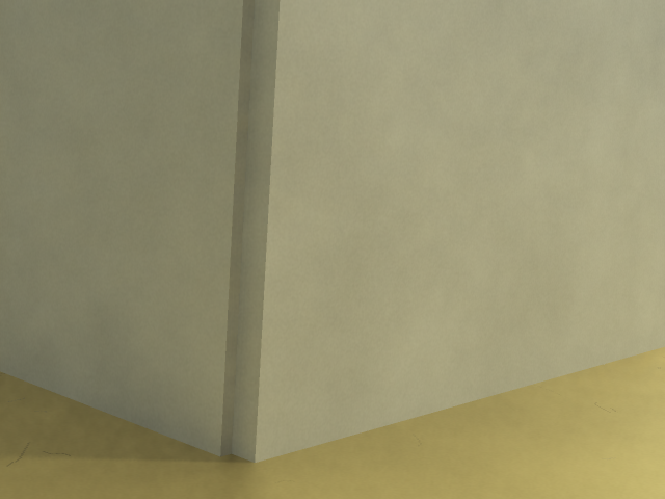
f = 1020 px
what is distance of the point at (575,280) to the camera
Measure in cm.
33.9
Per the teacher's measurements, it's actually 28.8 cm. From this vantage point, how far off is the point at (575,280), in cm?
28.8
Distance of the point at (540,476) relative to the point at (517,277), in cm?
7.4
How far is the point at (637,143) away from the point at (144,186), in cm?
16.2
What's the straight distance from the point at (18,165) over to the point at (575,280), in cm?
15.3
